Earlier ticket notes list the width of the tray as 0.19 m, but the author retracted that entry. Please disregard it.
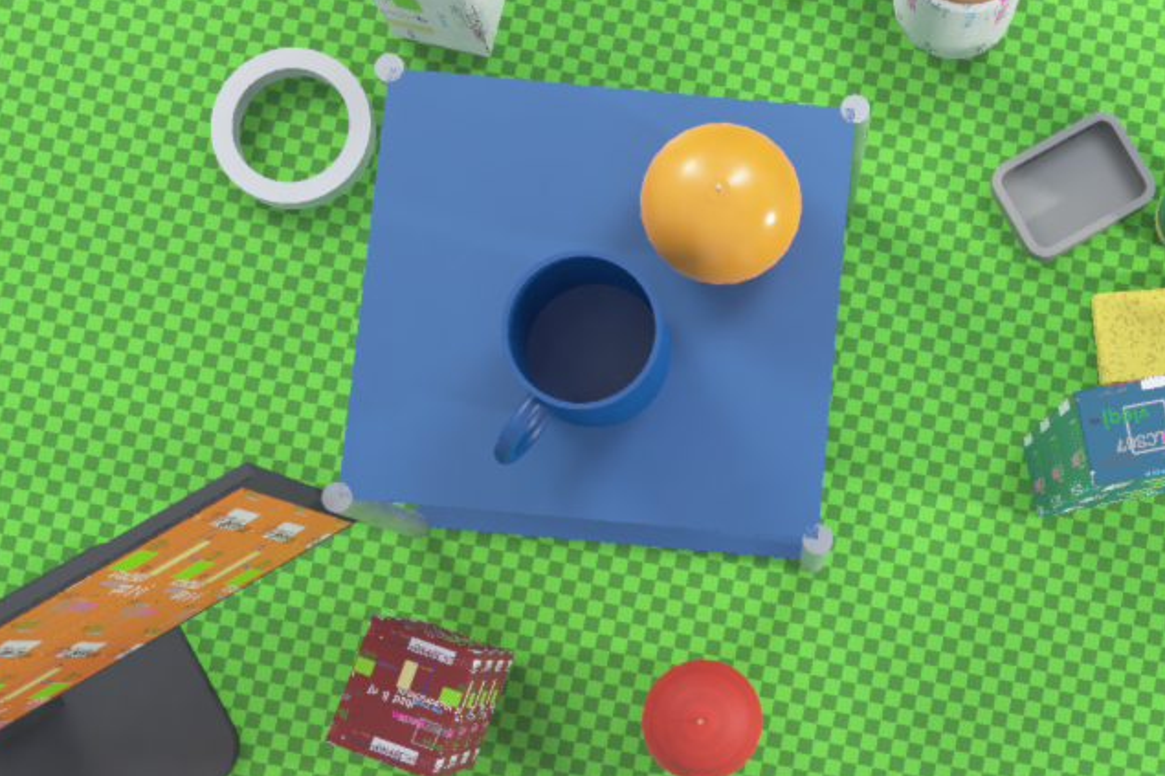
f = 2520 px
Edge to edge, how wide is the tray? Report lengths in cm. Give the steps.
Distance ≈ 165.6 cm
Edges: (1008, 222), (1136, 150)
Apparent span = √((1136 − 1008)² + (222 − 150)²) = 147 px
Real span = distance × apparent span ÷ focal length = 165.6 × 147 ÷ 2520 = 9.7 cm
